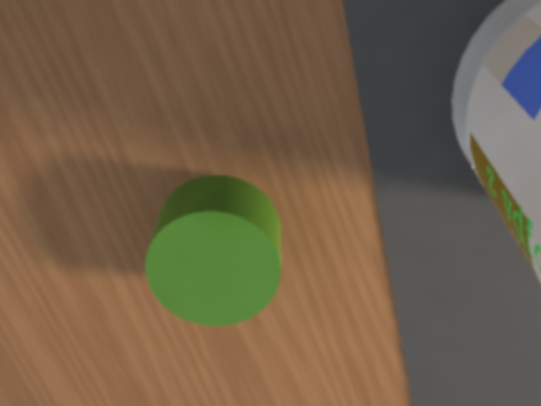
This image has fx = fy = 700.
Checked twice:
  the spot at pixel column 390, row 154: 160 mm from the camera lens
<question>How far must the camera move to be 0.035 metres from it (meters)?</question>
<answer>0.125 metres</answer>
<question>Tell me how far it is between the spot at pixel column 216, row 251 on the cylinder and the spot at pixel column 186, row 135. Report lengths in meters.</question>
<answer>0.028 metres</answer>
